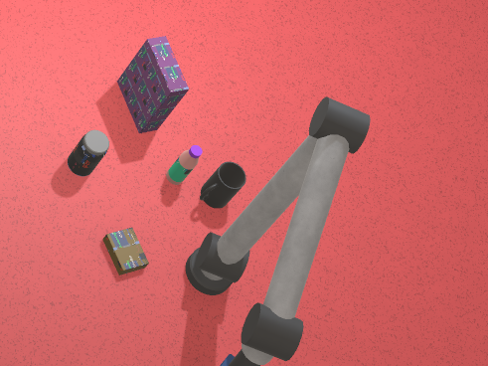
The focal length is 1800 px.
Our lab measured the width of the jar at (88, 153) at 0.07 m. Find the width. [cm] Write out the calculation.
Physical size = 7.0 cm (your figure)
There's nothing to calculate: the width is 7.0 cm.
